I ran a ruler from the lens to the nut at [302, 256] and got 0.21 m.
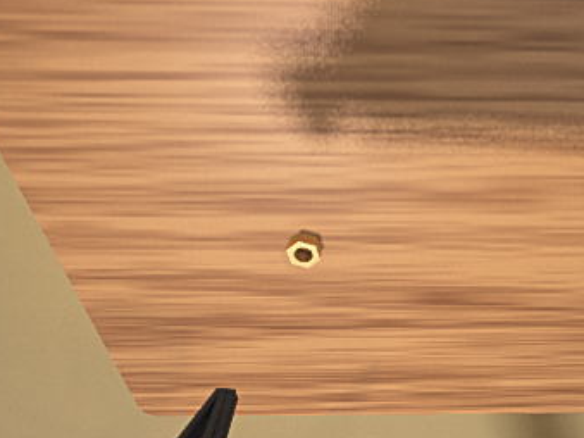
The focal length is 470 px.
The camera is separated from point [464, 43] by 0.151 m.
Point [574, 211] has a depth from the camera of 0.177 m.
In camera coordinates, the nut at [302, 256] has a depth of 0.21 m.
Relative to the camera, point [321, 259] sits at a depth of 0.213 m.
